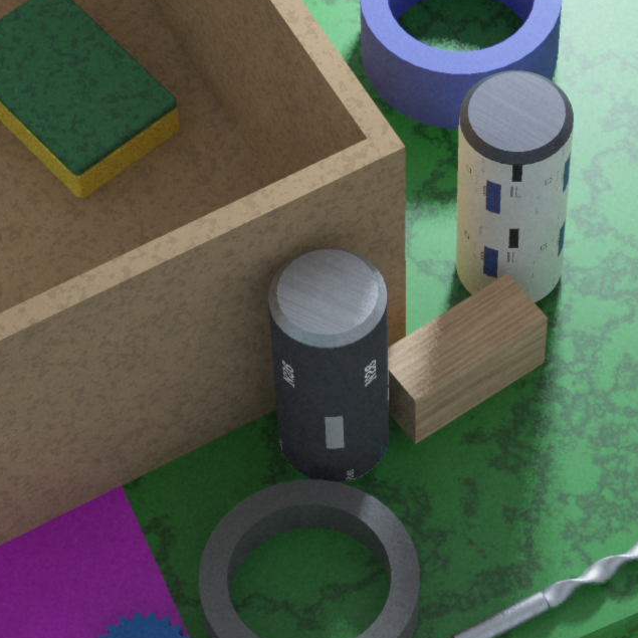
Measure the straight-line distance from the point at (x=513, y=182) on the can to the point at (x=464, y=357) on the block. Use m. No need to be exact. 0.1 m
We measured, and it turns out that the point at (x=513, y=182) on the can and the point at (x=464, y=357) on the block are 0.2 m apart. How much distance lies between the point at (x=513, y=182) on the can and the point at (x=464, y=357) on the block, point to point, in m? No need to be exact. 0.2 m
